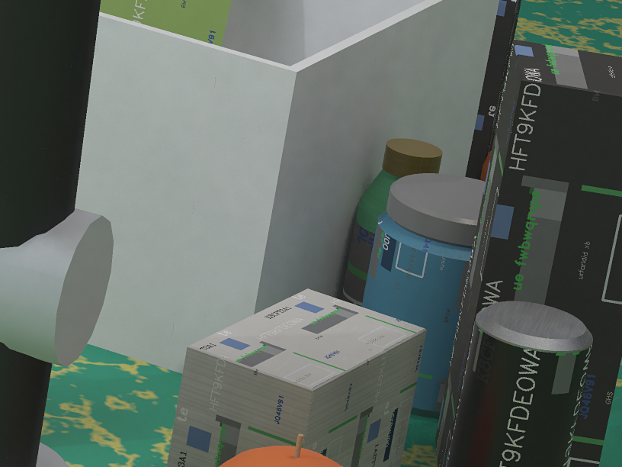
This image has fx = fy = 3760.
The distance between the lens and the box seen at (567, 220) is 6 ft.
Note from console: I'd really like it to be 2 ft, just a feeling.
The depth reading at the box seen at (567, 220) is 6 ft.
